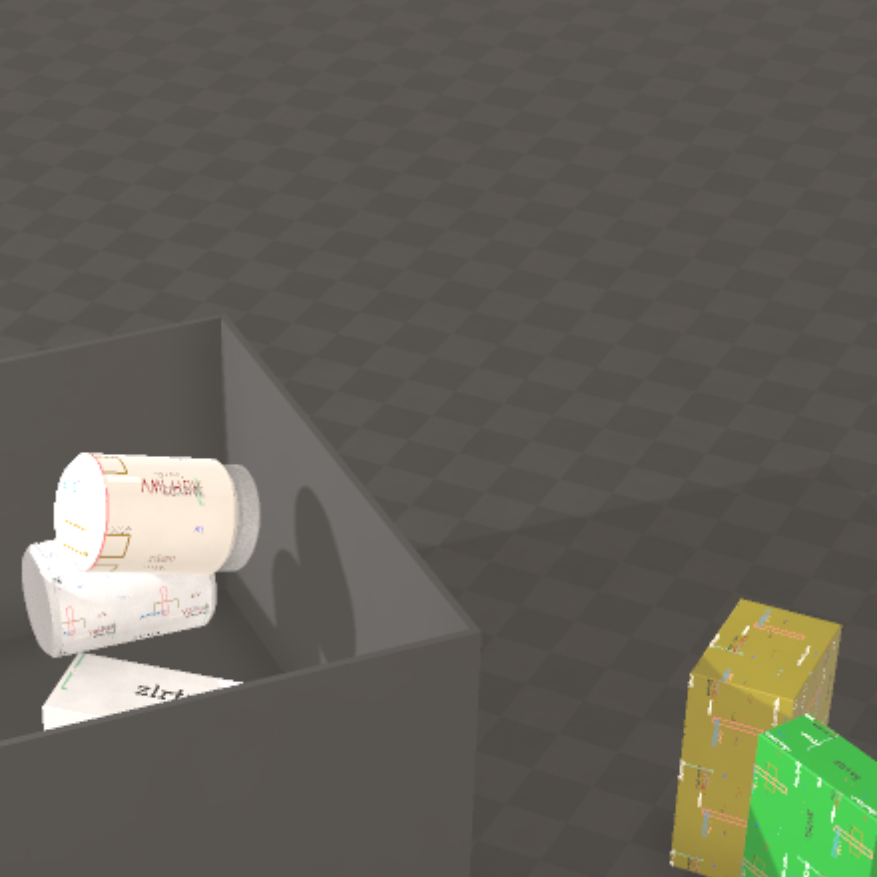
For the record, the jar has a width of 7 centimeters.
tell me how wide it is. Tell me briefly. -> 7 centimeters wide.
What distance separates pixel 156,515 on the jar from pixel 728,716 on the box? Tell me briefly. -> 36 centimeters
